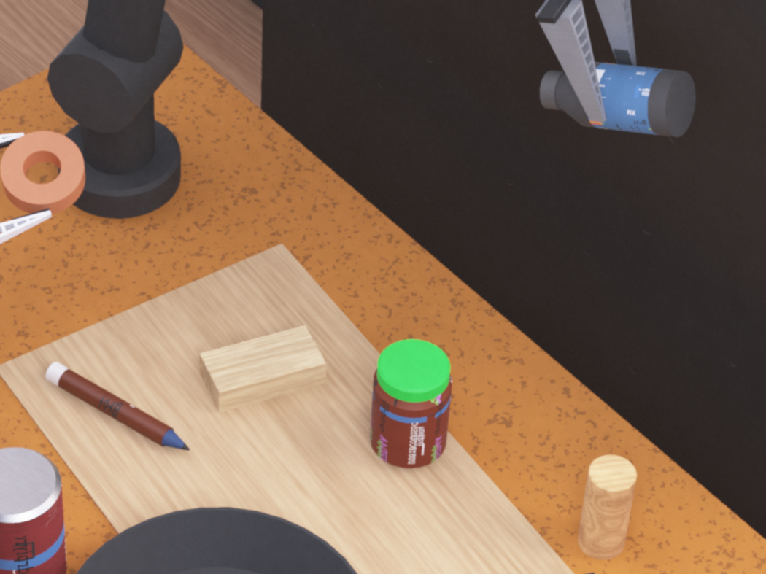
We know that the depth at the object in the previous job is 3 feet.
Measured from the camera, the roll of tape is 7.2 feet away.
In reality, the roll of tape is 0.2 feet wide.
